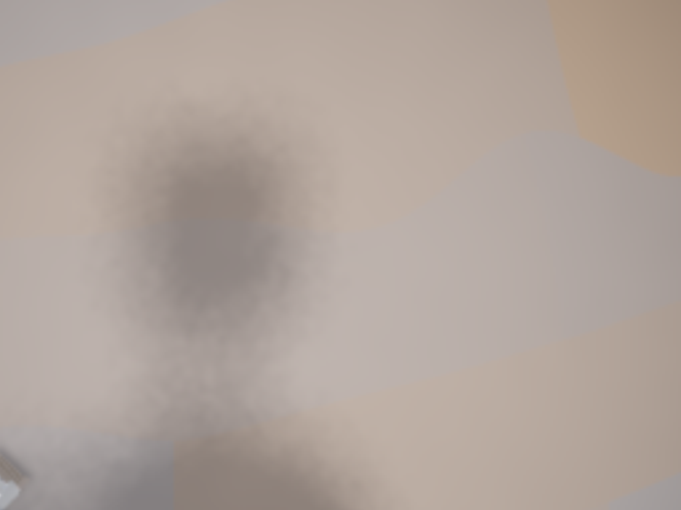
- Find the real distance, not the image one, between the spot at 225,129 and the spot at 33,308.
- Estimated: 0.063 metres.
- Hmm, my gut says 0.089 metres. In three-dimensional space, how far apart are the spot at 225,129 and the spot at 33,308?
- I'd say 0.063 metres.
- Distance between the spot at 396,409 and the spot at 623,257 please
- Roughly 0.077 metres in a straight line.
